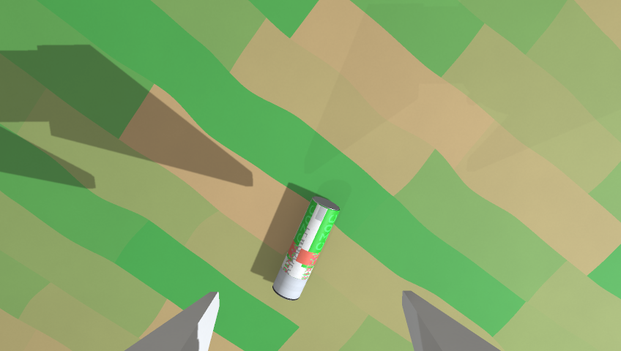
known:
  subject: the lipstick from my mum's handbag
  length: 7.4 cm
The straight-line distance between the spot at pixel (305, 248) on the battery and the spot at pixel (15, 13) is 16 cm.
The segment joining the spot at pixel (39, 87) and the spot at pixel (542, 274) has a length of 26 cm.
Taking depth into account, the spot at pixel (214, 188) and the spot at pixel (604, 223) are 19 cm apart.
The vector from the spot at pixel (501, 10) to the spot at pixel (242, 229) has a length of 16 cm.
